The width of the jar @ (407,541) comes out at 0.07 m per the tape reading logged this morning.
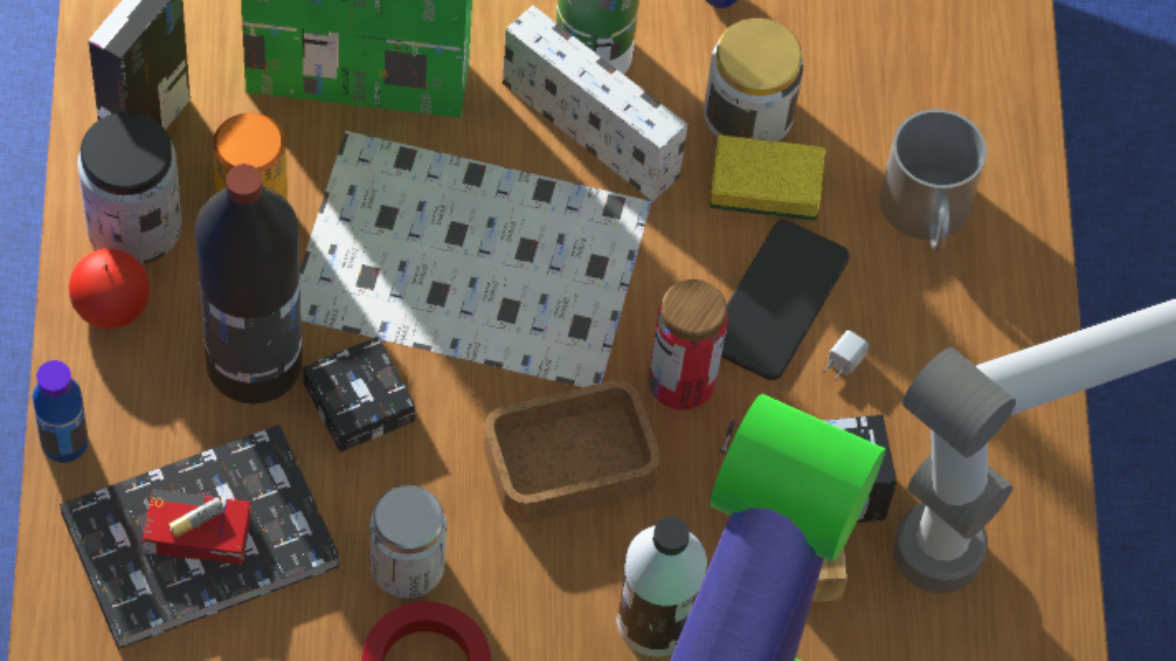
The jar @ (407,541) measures 0.07 m across.
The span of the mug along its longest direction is 0.13 m.
